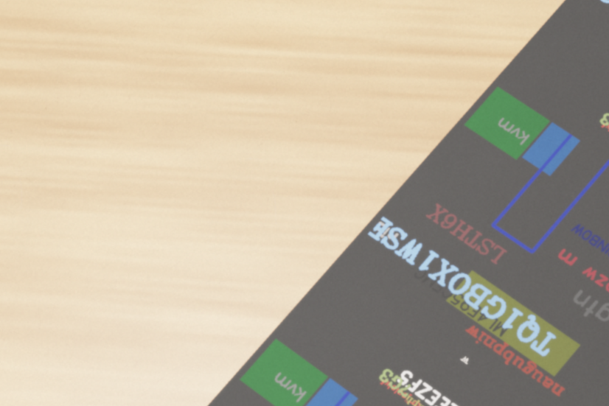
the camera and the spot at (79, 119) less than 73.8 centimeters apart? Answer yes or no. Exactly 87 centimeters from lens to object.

No.

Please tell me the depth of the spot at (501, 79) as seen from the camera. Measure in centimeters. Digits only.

84.1

